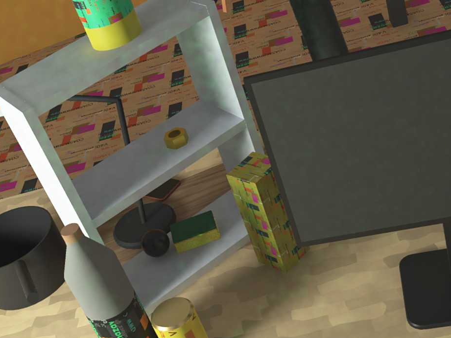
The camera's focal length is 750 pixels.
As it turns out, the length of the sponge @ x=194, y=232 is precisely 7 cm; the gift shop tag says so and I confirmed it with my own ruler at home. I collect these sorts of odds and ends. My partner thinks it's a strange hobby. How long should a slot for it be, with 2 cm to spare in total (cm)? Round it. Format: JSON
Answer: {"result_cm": 9}
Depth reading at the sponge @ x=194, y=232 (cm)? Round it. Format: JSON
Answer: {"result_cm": 113}
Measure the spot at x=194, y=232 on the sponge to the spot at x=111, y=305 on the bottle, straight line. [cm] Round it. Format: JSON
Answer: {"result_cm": 25}
